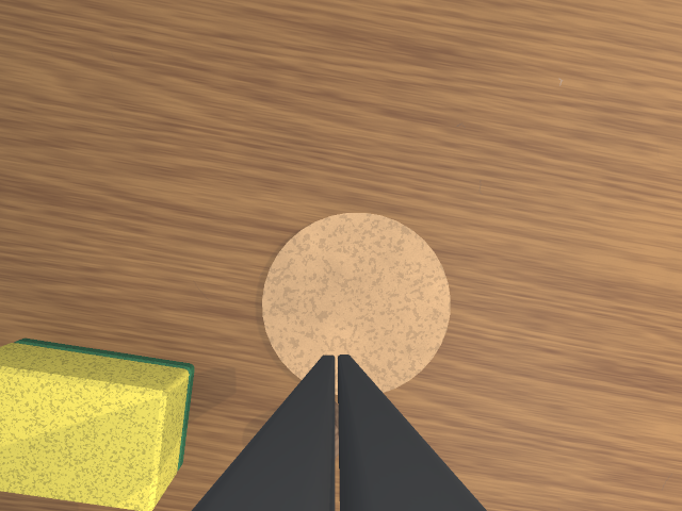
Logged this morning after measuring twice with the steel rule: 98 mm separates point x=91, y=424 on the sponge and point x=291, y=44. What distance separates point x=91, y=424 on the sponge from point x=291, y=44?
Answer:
98 mm
